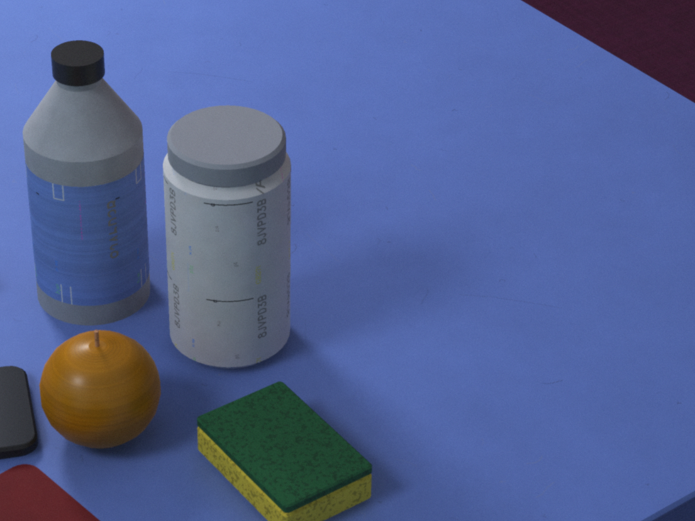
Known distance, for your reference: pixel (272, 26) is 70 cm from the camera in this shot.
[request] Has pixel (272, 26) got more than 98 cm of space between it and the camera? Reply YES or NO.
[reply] NO
